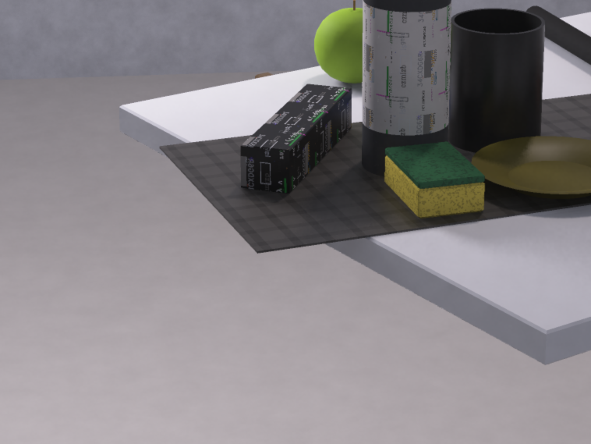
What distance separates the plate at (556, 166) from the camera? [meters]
1.87 m
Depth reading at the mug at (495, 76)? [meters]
1.88 m
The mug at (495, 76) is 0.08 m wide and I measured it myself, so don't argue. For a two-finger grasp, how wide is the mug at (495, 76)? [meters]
0.08 m
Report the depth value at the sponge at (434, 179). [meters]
1.69 m
